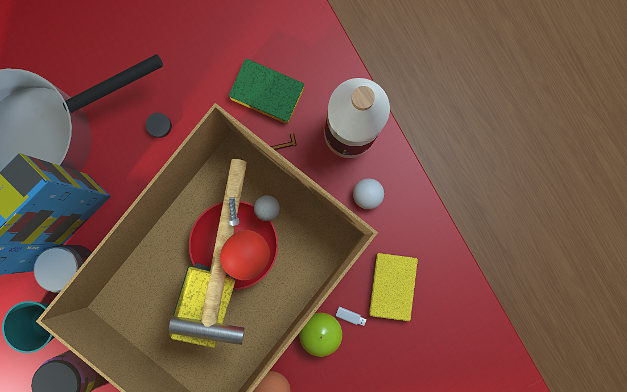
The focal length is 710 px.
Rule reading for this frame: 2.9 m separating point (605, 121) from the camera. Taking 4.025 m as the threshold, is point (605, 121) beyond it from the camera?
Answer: nope
